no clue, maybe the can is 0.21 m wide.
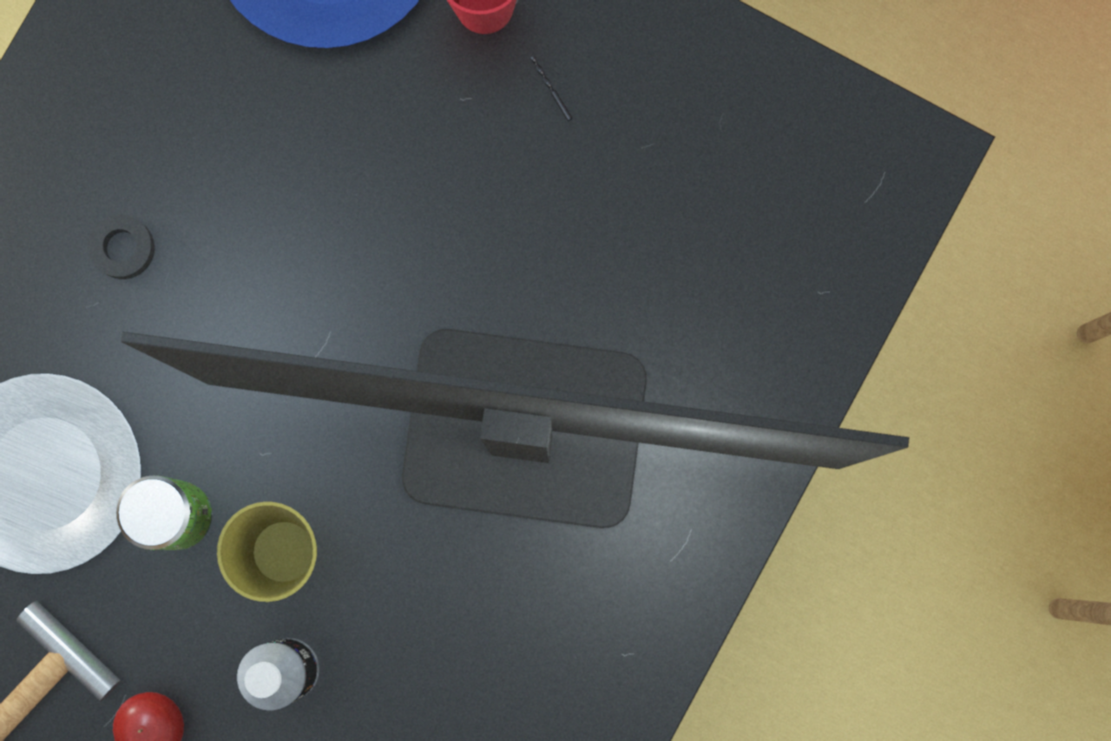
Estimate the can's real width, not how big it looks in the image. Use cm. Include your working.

Depth: about 174.4 cm
Endpoints: (164, 477), (164, 549)
Apparent size = 549 - 477 = 72 px
Focal length: about 1950 px
Actual size = depth * apparent size / focal length = 174.4 * 72 / 1950 = 6.4 cm
